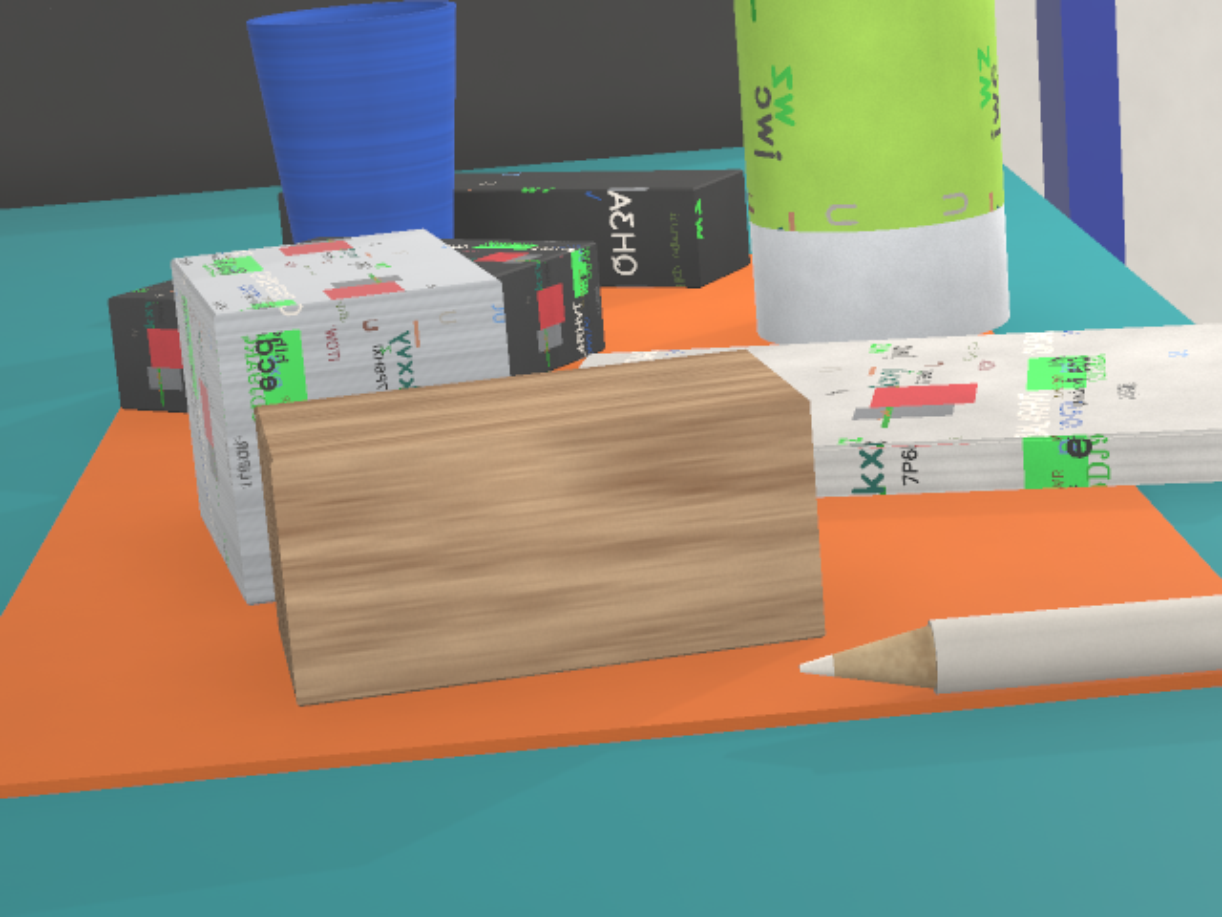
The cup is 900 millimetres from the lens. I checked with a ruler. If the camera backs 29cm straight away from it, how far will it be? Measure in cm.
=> 119cm
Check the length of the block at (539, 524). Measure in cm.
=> Approx. 10.4cm
